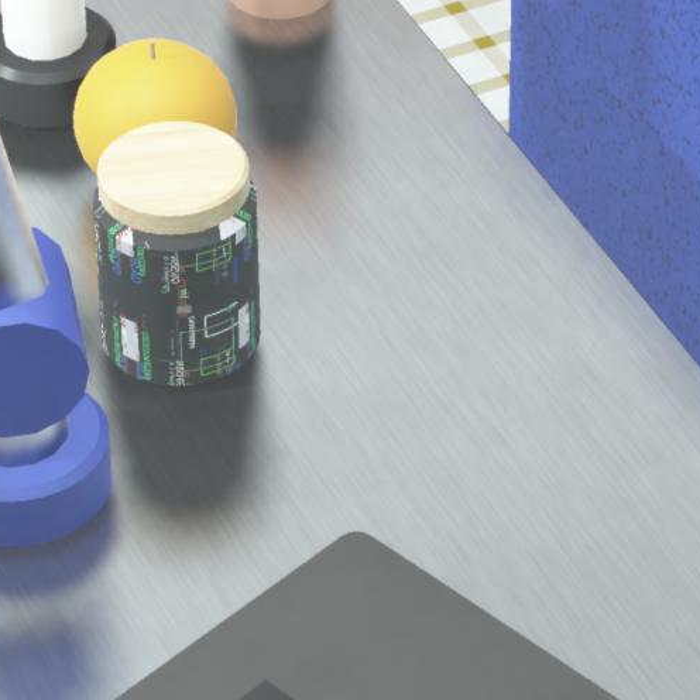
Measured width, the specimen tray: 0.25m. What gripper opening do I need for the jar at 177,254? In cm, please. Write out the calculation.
Depth: about 180.4 cm
Edges: (96, 257), (257, 250)
Apparent size = sqrt((257 - 96)^2 + (257 - 250)^2) = 161 px
Focal length: about 3950 px
Real size = depth * apparent size / focal length = 180.4 * 161 / 3950 = 7.4 cm
